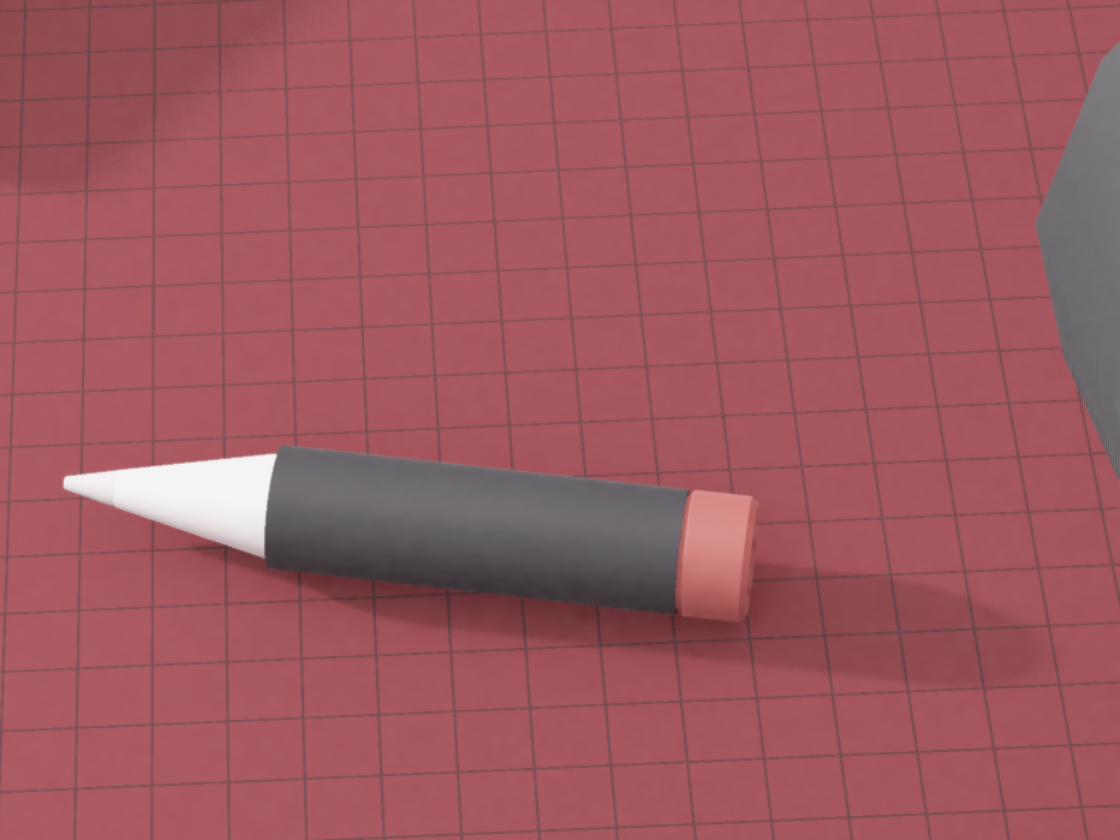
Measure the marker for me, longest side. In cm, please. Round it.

10 cm, roughly.

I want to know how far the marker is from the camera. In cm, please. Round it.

The camera is 61 cm from the marker.

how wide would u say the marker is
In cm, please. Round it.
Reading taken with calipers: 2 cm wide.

2 cm wide.

